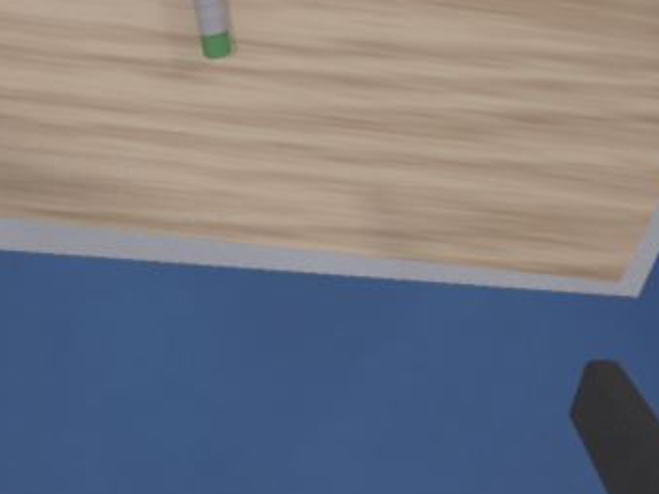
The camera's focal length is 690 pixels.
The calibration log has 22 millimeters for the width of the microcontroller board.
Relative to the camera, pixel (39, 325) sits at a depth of 1304 millimeters.
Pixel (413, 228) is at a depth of 421 millimeters.
